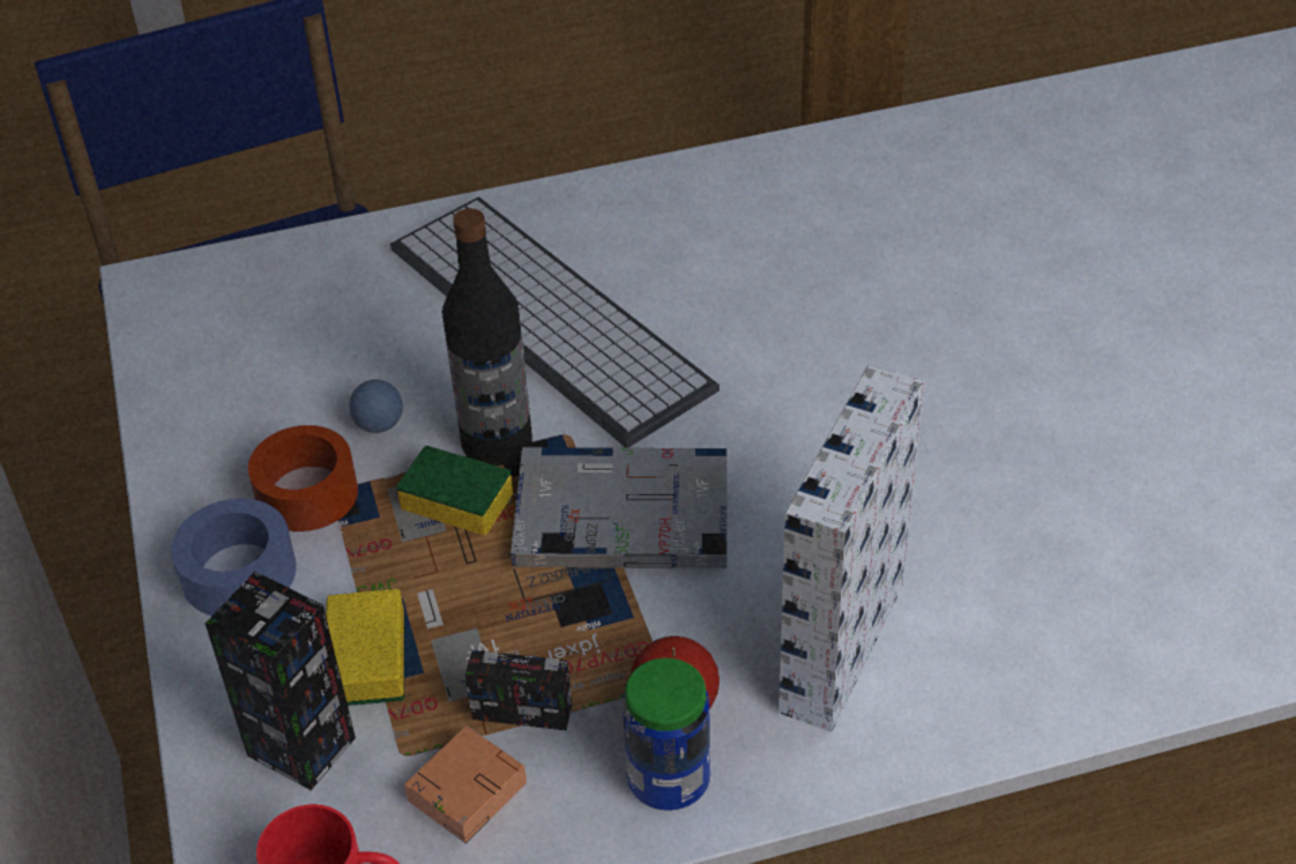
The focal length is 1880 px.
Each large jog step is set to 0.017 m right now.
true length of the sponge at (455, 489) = 0.11 m
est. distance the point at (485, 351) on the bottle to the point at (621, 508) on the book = 0.21 m
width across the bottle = 0.07 m
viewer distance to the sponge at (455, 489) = 1.89 m
